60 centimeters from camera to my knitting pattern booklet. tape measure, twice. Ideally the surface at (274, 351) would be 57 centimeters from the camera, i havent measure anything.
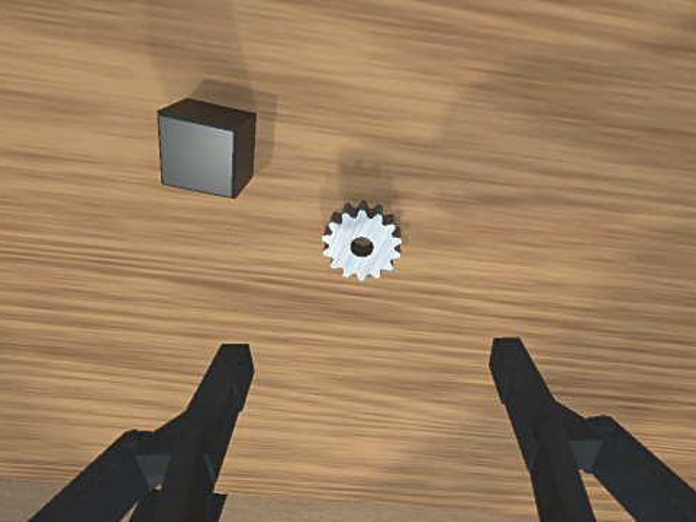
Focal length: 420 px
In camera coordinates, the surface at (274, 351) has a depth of 28 centimeters.
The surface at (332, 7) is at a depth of 17 centimeters.
